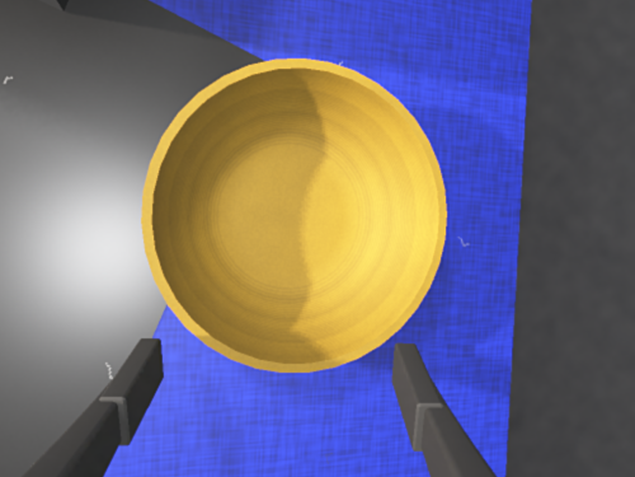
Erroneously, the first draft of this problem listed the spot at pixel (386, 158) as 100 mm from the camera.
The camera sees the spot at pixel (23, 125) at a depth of 148 mm.
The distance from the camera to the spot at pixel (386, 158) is 168 mm.
